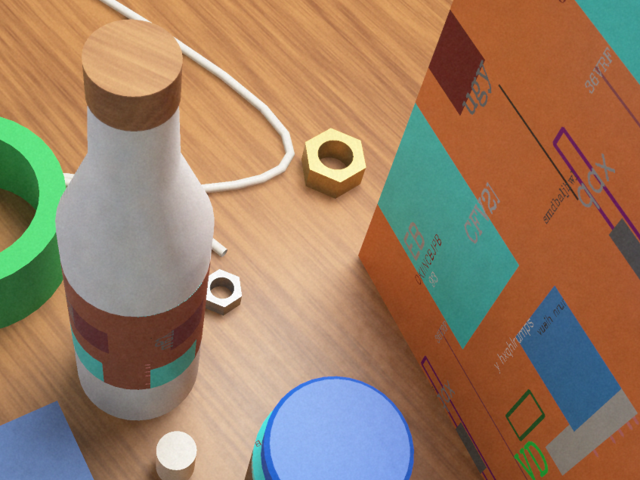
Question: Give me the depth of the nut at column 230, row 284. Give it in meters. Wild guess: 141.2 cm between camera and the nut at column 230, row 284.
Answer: Around 0.516 meters.

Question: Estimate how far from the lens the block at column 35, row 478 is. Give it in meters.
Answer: Roughly 0.424 meters from the viewpoint.

